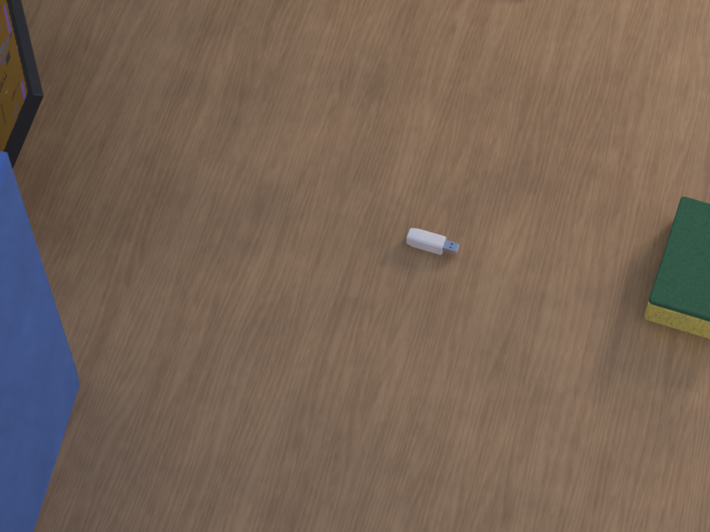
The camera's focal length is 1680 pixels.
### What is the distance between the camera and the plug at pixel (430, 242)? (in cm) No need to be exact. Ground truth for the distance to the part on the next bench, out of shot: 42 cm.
137 cm

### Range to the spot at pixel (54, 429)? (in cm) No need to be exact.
127 cm

